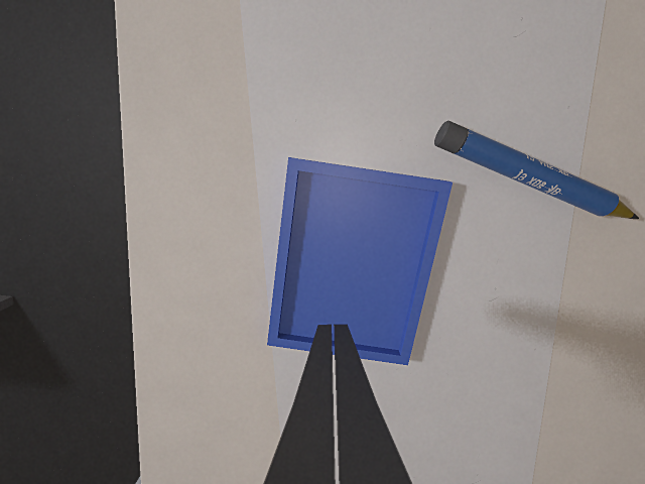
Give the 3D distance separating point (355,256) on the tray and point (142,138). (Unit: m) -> 0.163 meters
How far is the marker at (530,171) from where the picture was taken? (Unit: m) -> 0.201 meters
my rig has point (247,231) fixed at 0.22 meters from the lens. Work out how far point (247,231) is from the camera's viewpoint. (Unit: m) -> 0.22 meters
